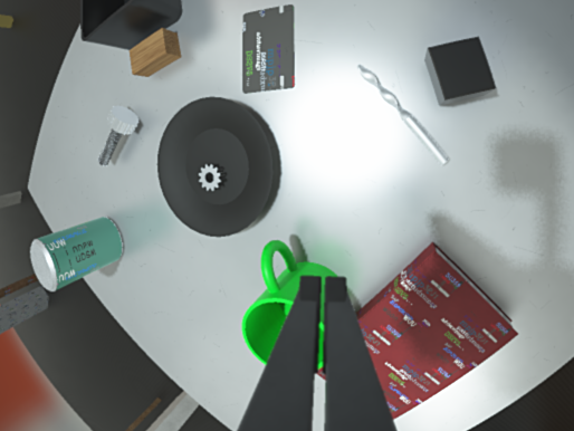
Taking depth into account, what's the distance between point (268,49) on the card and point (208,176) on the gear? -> 0.139 m
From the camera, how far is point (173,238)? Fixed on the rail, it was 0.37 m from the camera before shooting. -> 0.37 m
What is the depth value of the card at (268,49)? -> 0.277 m
